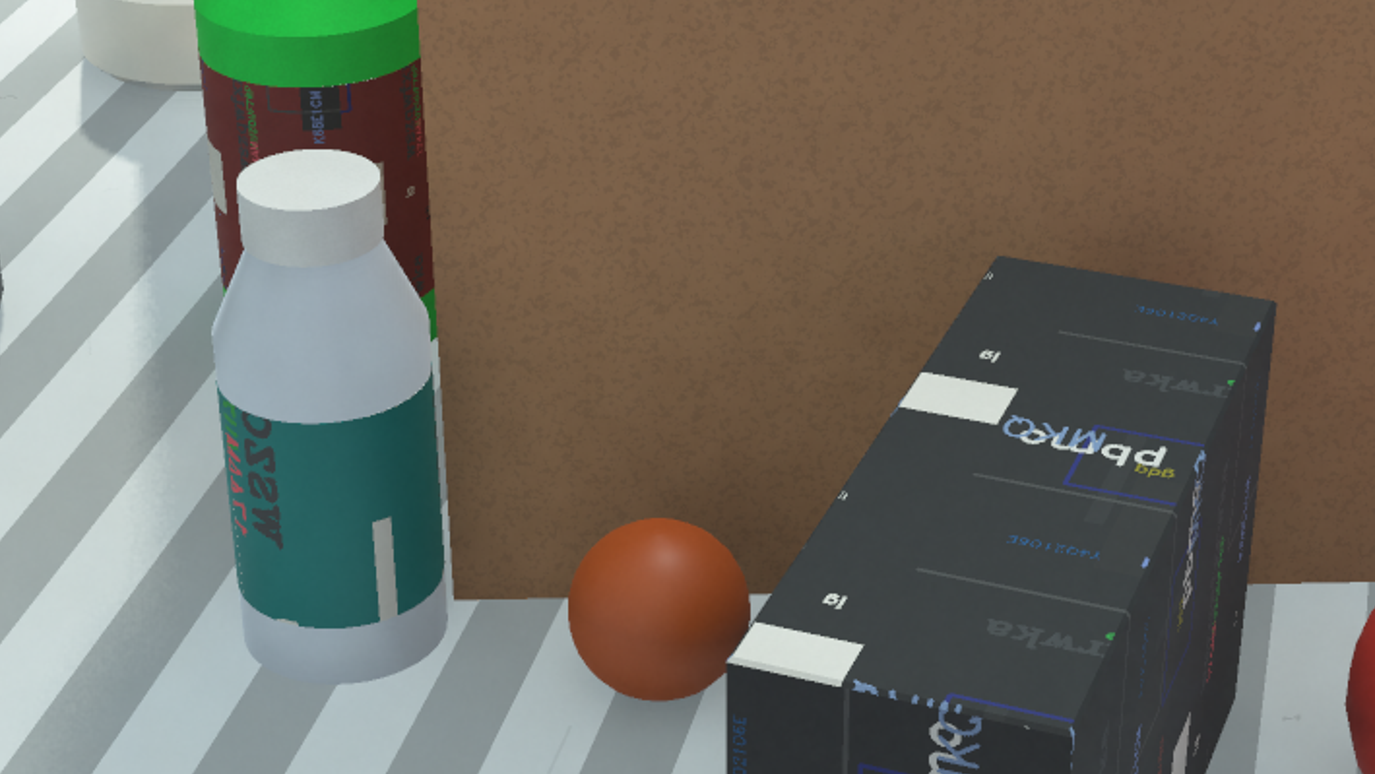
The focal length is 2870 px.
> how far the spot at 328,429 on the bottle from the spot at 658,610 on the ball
7.9 centimeters
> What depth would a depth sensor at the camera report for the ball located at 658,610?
60.6 centimeters
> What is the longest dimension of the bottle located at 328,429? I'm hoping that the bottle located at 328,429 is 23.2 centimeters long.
11.8 centimeters
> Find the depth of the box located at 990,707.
45.9 centimeters
